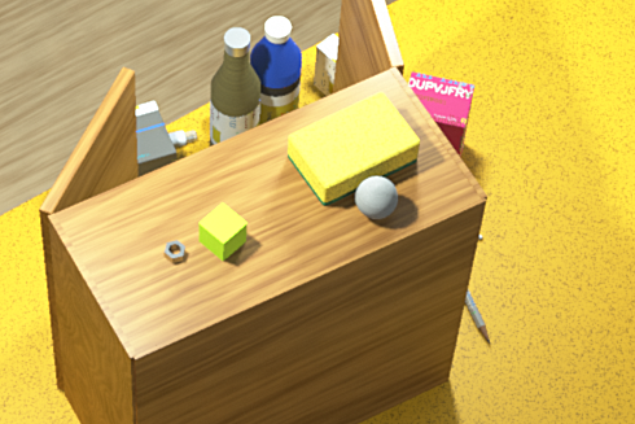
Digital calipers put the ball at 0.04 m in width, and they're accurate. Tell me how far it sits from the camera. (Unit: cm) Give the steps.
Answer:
True span ≈ 4.0 cm (from the question)
Edges: (355, 197), (397, 197)
Apparent span = 397 - 355 = 42 px
Focal length ≈ 2200 px
Depth = focal length * true span / apparent span = 2200 * 4.0 / 42 = 209.5 cm
